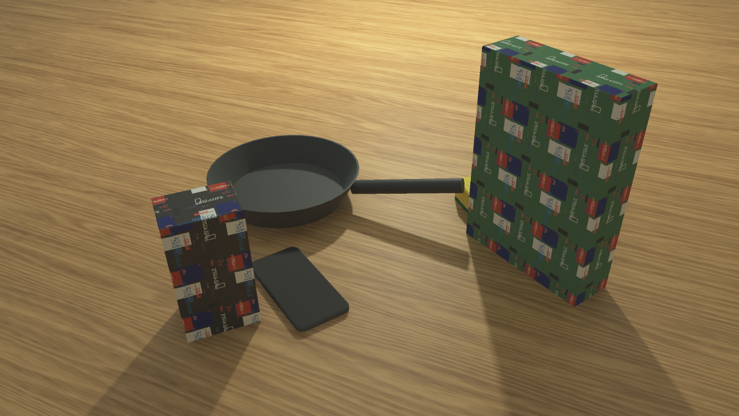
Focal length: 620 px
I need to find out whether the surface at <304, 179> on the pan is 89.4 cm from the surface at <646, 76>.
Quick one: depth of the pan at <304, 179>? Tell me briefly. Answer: Looks like 103.6 cm.
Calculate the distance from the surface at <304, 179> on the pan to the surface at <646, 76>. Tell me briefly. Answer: They're about 84.5 cm apart.
